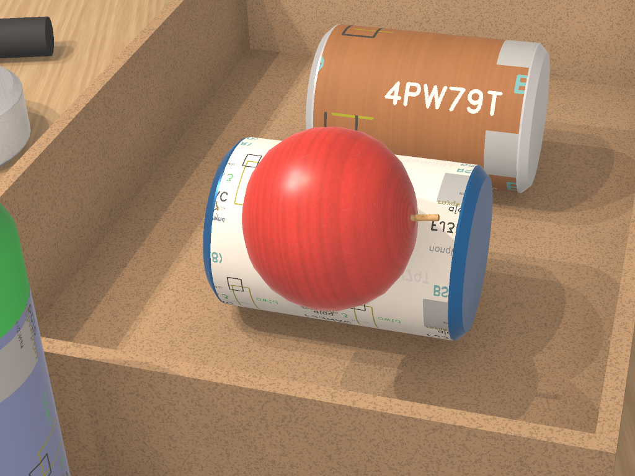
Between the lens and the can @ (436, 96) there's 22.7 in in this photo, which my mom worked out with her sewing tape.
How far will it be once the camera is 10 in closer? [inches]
It works out to 12.7 in.
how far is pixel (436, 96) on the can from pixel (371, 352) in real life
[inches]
Straight line: 5.3 in.
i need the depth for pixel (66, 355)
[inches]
It's 16.2 in away.
